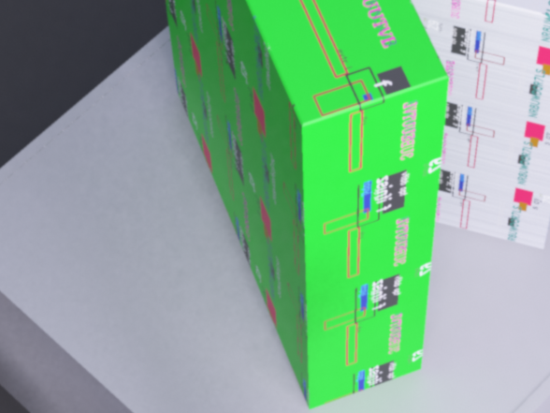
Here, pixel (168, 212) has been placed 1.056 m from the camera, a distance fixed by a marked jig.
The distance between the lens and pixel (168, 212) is 1.056 m.
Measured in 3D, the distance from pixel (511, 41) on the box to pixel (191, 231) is 0.237 m.
